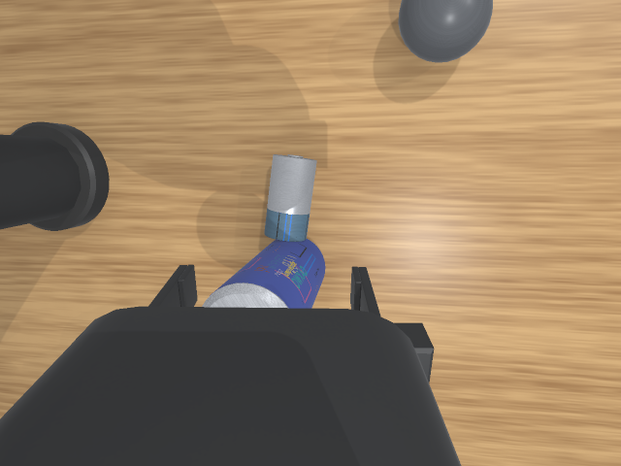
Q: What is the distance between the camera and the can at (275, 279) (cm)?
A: Around 21.3 cm.
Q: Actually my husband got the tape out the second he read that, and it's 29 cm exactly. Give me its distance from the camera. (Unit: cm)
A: According to the information above, 29 cm.
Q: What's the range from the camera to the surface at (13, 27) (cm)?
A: The depth is 44.5 cm.
